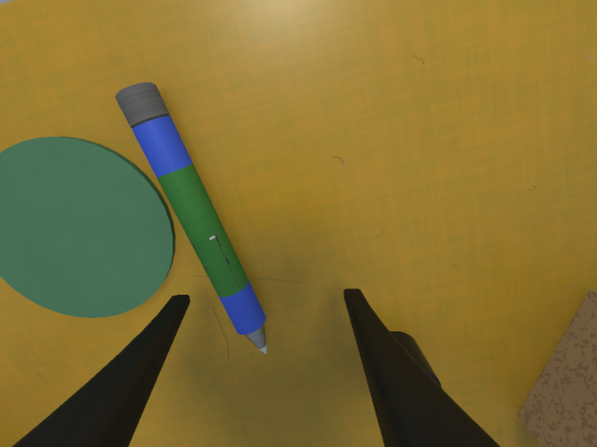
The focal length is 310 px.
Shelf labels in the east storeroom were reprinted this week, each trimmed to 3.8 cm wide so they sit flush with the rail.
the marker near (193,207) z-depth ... 13.1 cm
